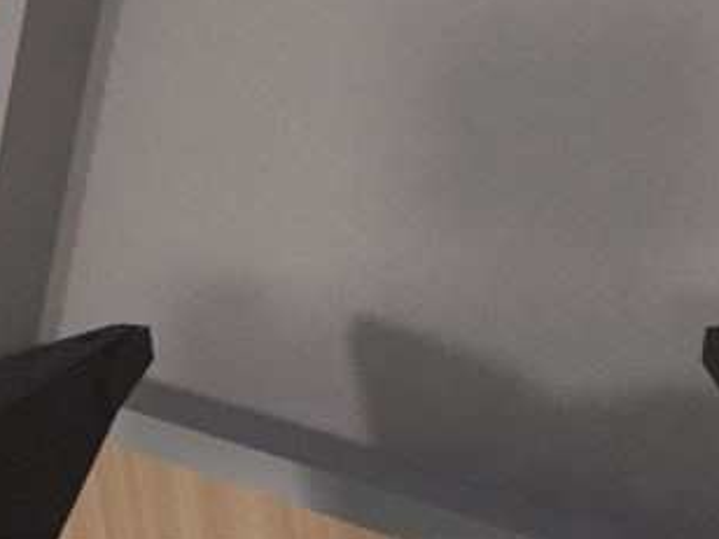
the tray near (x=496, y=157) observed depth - 15.2cm
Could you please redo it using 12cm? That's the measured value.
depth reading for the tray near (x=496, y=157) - 12cm
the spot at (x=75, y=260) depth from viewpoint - 14.5cm
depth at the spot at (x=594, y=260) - 11.5cm
